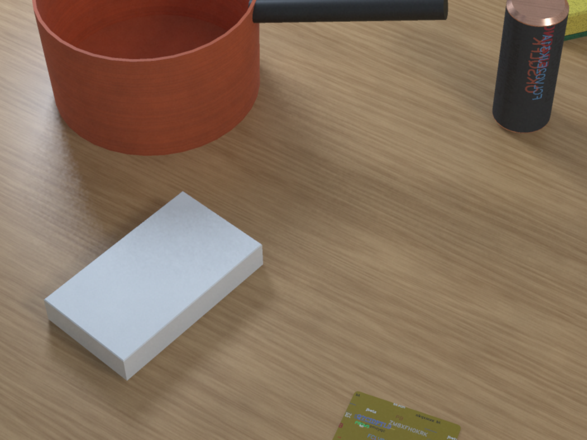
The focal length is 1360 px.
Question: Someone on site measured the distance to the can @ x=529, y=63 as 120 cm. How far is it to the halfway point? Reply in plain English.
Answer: That would be 60 cm.

